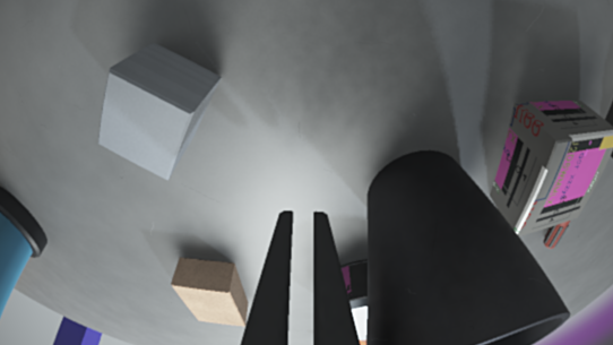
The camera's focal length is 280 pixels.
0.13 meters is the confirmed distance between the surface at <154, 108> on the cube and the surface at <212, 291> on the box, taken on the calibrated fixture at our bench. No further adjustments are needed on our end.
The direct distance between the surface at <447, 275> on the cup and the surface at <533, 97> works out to 0.1 meters.
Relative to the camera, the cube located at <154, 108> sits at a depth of 0.072 meters.
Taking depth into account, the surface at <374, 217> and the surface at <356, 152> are 0.03 meters apart.
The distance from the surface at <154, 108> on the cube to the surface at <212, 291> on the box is 0.13 meters.
